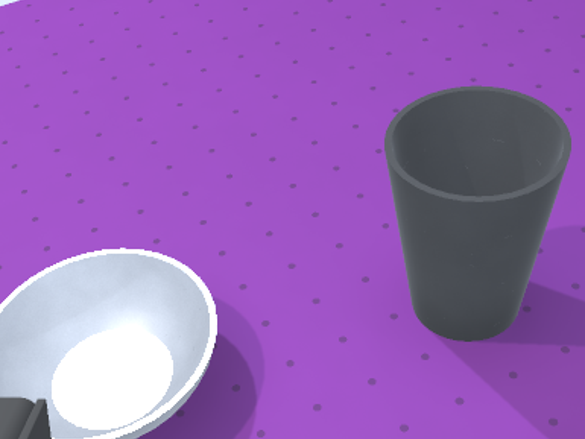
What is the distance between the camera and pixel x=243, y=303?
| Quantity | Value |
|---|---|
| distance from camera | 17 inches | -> 17 inches
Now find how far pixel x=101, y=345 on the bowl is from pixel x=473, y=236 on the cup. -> Roughly 7.6 inches
